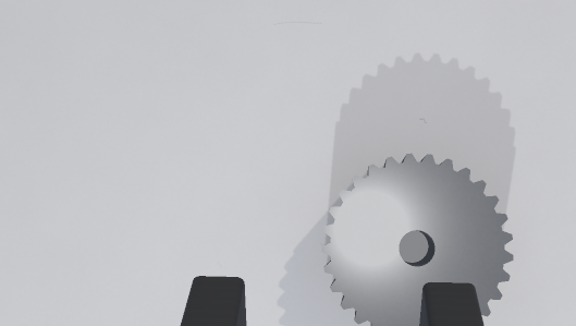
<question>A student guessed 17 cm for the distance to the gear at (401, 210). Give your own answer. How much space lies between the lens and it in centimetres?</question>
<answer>20.5</answer>
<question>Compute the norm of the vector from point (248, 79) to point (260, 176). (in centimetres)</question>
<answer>2.9</answer>
